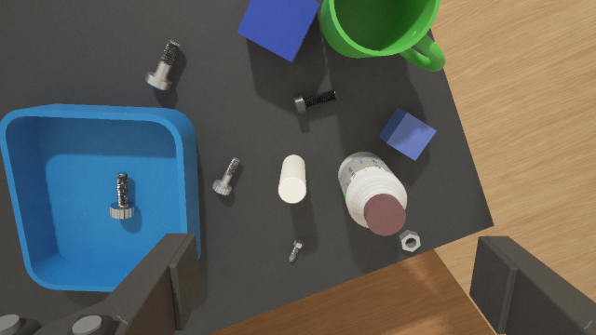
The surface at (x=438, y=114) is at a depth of 35.3 cm.
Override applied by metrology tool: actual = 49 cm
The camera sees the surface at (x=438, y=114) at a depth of 49 cm.
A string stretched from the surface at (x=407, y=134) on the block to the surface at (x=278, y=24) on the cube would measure 20.7 cm.
